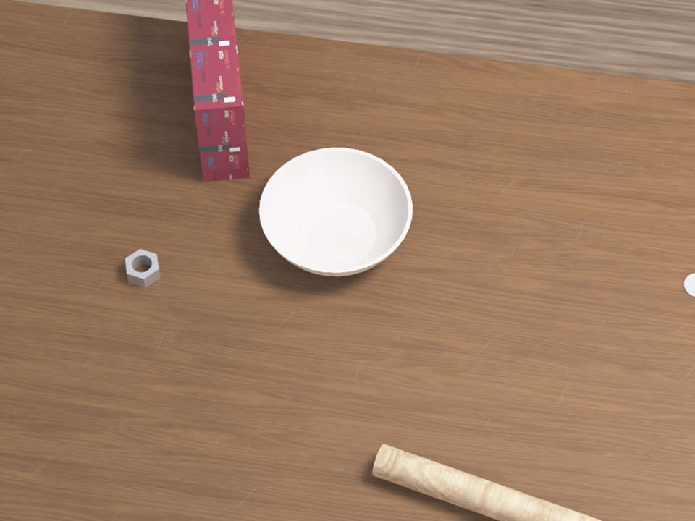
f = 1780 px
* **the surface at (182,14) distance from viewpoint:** 2.47 m
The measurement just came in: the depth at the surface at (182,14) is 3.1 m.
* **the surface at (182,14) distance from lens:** 3.1 m
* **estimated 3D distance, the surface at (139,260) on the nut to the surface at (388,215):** 0.26 m
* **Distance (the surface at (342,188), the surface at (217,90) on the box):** 0.17 m
